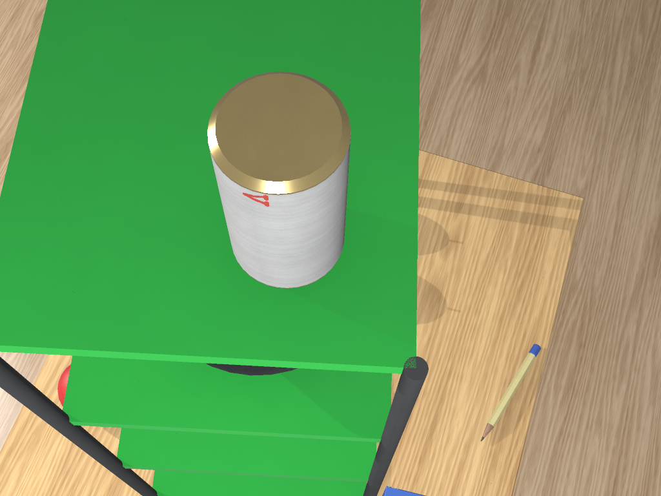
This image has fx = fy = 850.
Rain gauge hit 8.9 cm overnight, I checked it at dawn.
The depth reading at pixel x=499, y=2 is 234.1 cm.
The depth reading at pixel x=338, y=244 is 46.8 cm.
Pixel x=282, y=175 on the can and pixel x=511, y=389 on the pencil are 74.4 cm apart.
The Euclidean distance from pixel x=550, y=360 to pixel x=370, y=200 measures 151.6 cm.
